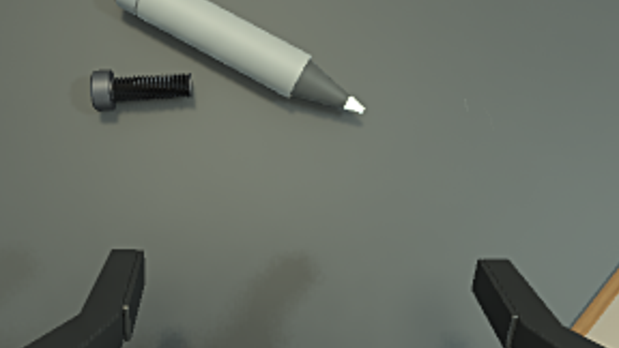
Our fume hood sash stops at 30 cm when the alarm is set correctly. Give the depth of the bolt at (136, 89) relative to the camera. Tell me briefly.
22.1 cm or so.
